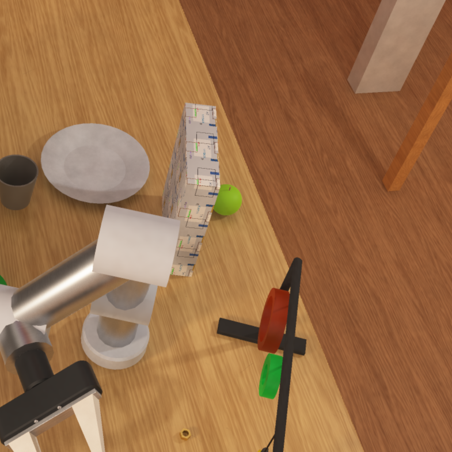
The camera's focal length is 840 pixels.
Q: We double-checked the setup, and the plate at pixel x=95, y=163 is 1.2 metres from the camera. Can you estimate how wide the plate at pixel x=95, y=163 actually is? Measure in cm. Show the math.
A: Depth ≈ 120.0 cm (from the question)
Edge pixels: (41, 152), (148, 174)
Size in the image = √((148 - 41)² + (174 - 152)²) = 109 px
Actual size = depth × size in the image / focal length = 120.0 × 109 / 840 = 15.6 cm
